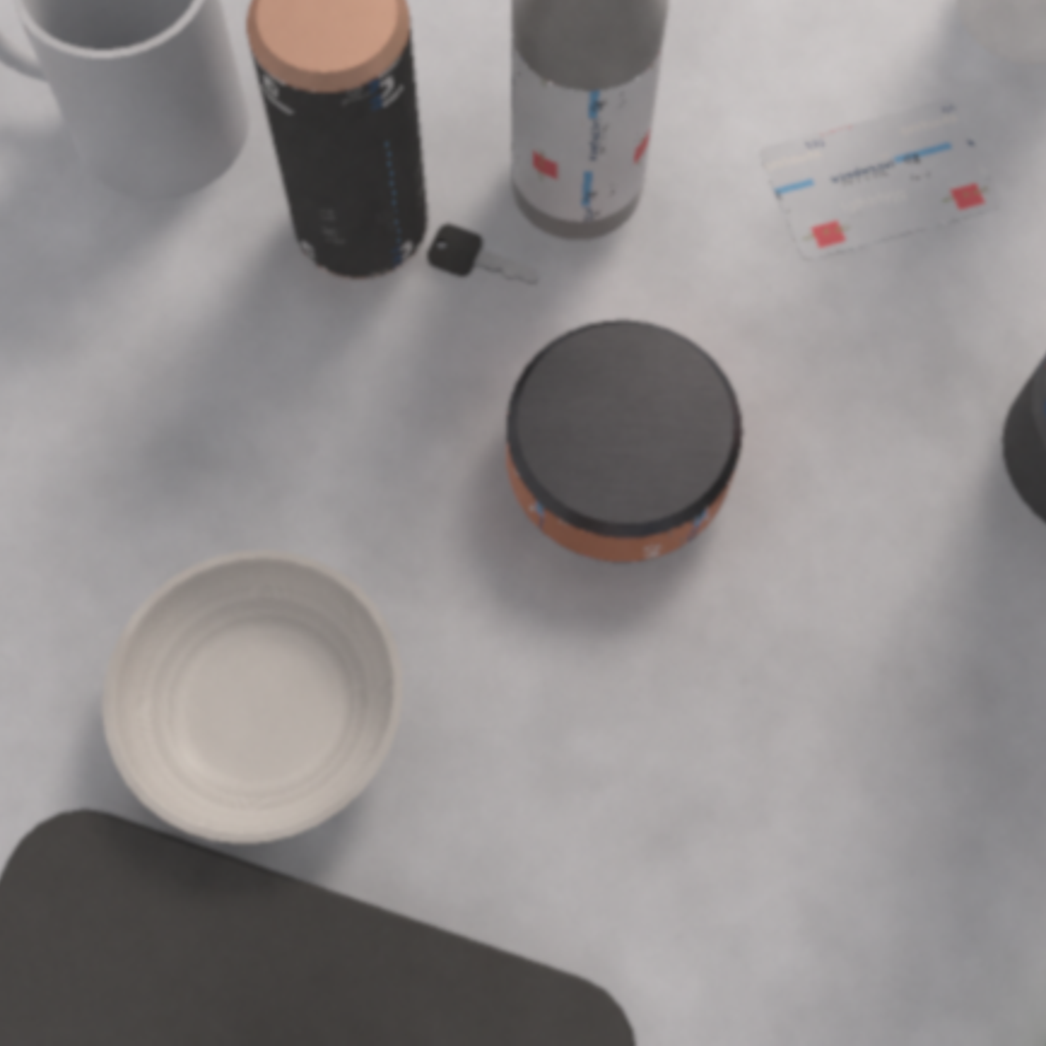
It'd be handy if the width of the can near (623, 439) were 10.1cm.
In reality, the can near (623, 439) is 8.3cm wide.
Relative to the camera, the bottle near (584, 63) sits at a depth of 54.8cm.
